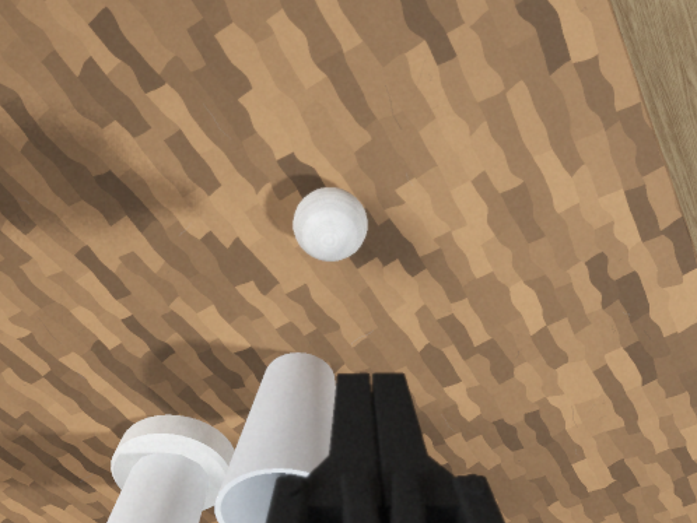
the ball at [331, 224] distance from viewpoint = 23.2 cm
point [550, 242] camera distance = 28 cm
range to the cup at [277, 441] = 24.5 cm
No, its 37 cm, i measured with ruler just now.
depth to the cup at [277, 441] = 37 cm
